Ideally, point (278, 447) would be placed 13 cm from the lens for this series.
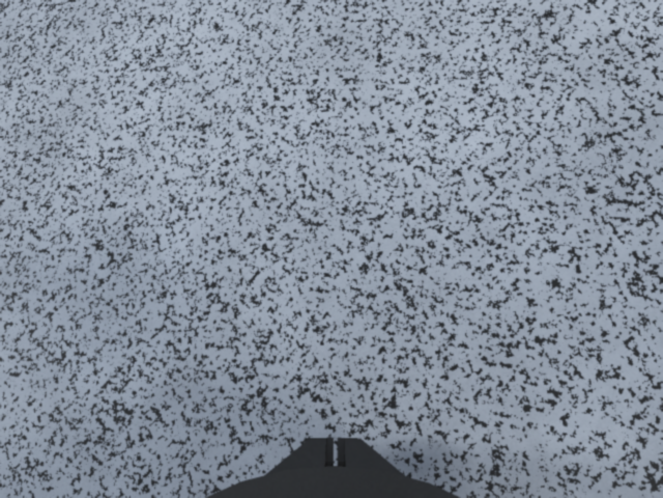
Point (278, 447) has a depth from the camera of 16.7 cm.
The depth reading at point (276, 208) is 19.3 cm.
